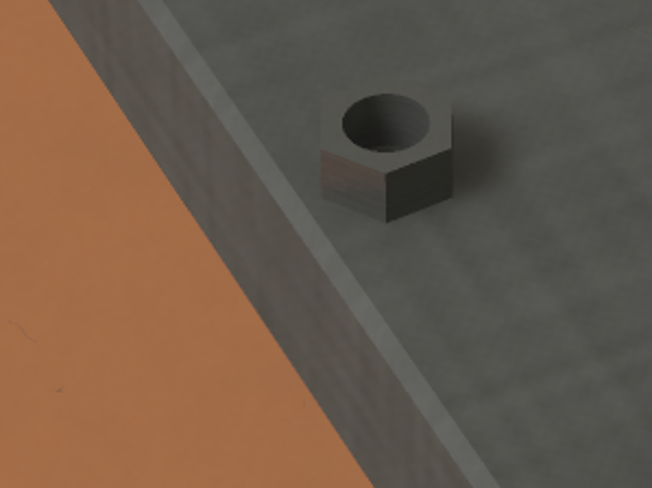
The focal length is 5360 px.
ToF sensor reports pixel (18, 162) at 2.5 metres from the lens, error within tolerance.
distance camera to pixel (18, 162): 2.5 metres.
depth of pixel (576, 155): 0.847 metres.
